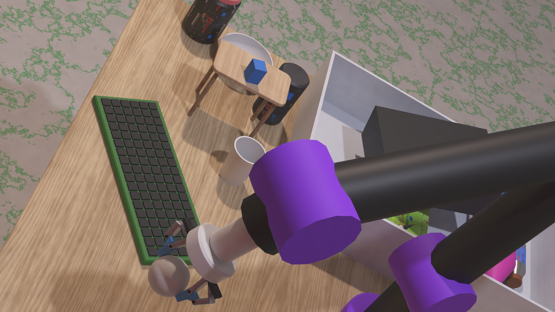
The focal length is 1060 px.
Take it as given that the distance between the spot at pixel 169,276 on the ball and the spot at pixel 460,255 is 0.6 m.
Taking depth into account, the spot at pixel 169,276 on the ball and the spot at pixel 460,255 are 0.6 m apart.
